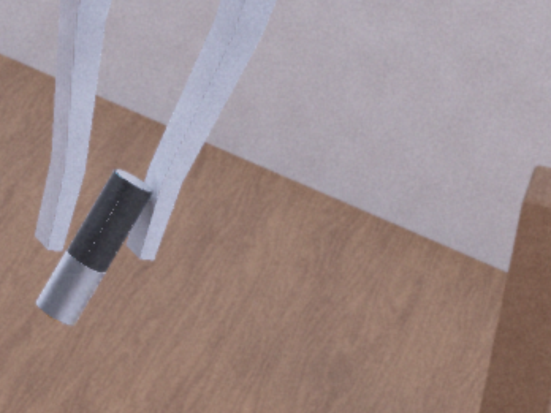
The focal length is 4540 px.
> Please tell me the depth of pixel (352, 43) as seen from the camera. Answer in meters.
5.85 m
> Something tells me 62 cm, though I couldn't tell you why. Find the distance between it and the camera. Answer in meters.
5.85 m
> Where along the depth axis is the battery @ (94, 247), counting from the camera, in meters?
1.42 m
